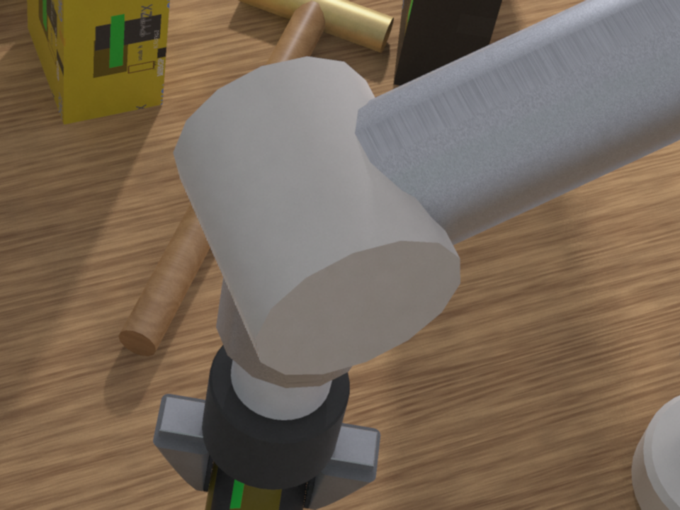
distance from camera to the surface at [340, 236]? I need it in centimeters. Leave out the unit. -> 58.2
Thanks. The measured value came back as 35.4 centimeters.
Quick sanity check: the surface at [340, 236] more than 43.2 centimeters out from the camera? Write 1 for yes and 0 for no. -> 0
